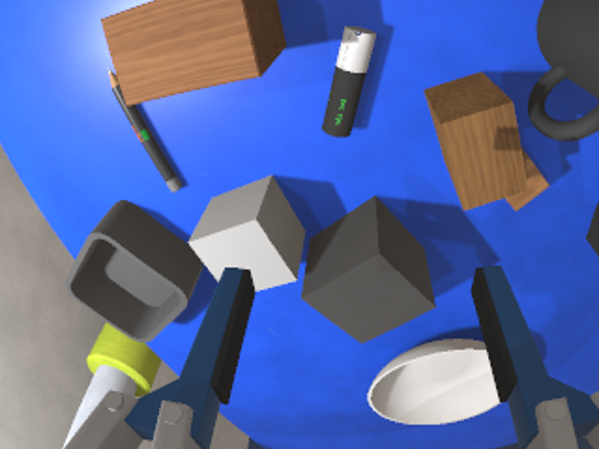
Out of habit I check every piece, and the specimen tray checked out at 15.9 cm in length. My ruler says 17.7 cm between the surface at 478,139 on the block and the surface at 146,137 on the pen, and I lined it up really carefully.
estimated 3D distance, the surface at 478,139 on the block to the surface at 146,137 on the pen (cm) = 17.7
